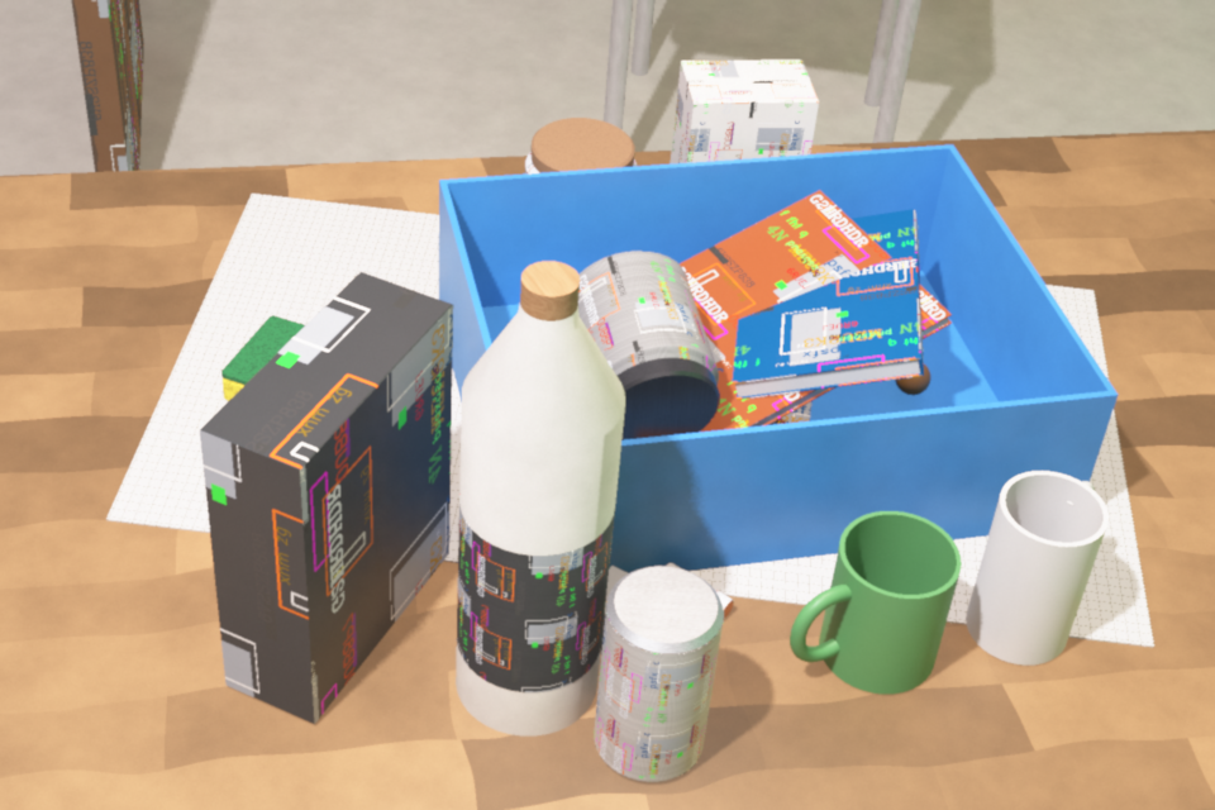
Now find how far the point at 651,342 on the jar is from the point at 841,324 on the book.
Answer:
6.3 inches
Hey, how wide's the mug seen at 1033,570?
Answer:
2.6 inches
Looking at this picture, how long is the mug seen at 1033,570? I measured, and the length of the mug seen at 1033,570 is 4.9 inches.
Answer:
4.9 inches
